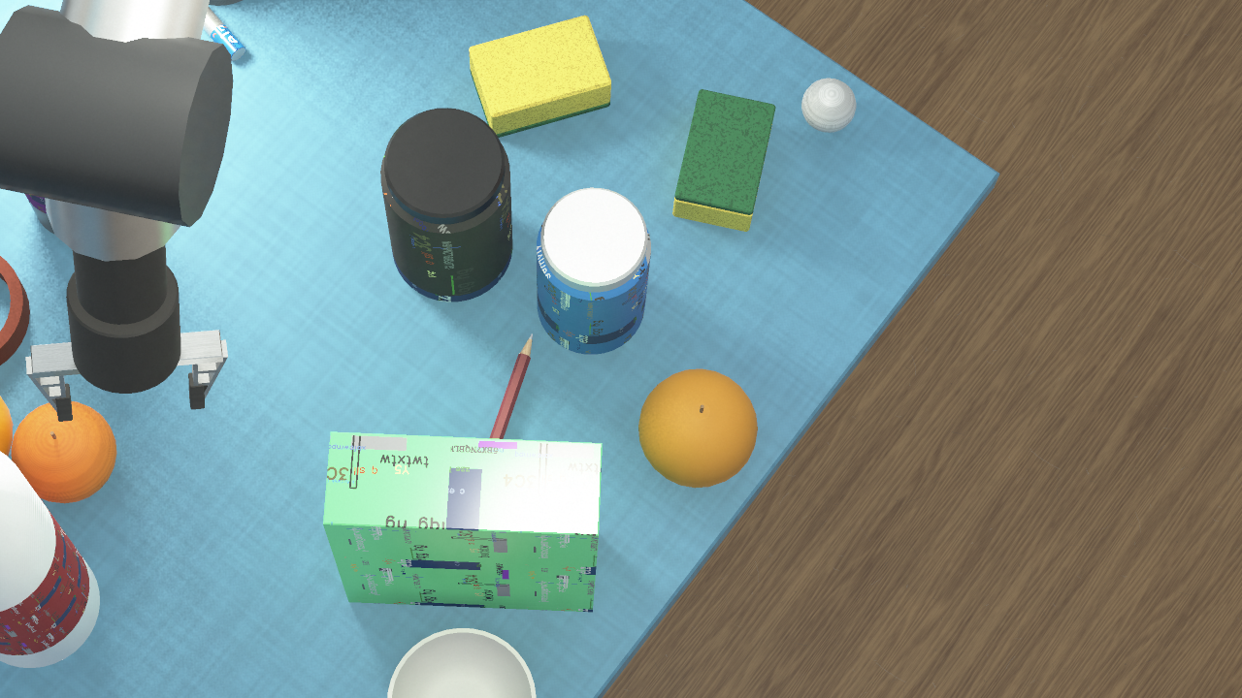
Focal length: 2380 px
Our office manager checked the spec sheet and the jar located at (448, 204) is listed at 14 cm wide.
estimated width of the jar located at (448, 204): 14 cm
